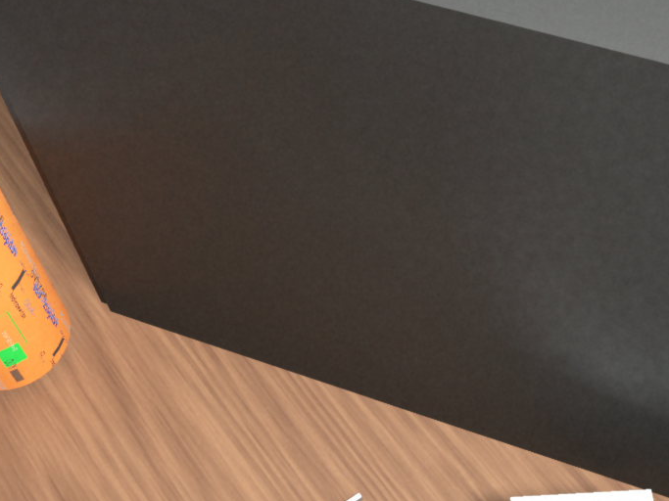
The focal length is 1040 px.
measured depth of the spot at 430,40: 30.4 centimetres
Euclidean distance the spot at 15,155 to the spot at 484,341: 33.3 centimetres
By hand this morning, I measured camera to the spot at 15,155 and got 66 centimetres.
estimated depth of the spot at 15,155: 66 centimetres
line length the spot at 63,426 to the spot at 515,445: 24 centimetres
